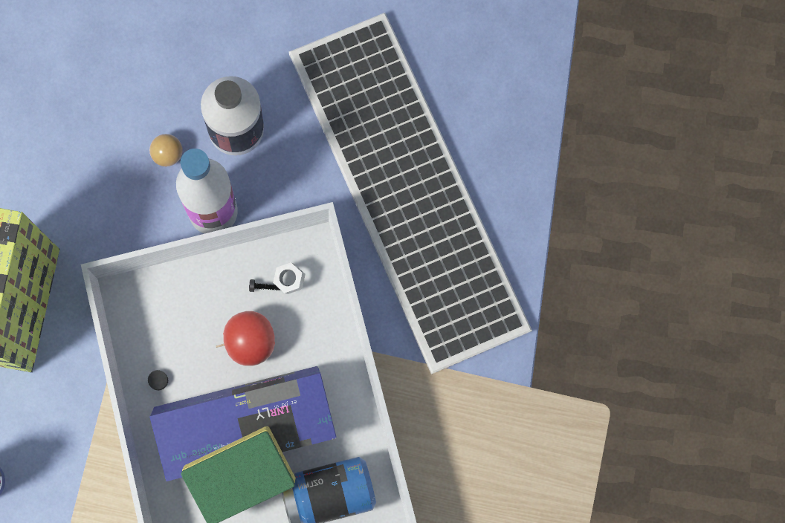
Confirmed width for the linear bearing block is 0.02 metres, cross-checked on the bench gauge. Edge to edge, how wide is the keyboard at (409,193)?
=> approx. 0.13 metres
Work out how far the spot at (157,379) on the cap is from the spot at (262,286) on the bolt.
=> approx. 0.17 metres
